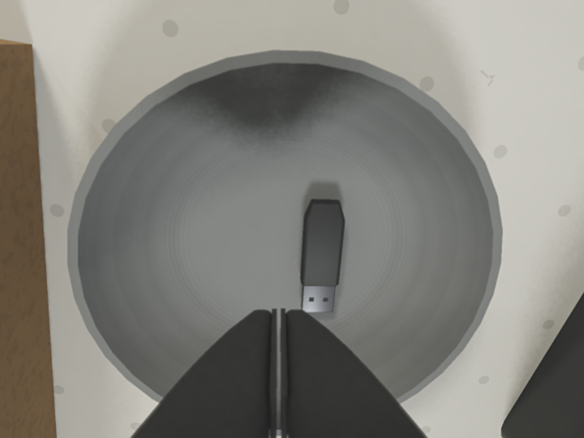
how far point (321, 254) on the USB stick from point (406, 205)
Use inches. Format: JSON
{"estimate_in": 1.3}
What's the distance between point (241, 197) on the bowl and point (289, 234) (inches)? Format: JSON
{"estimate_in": 0.9}
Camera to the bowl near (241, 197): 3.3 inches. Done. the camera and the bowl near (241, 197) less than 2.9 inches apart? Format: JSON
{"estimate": false}
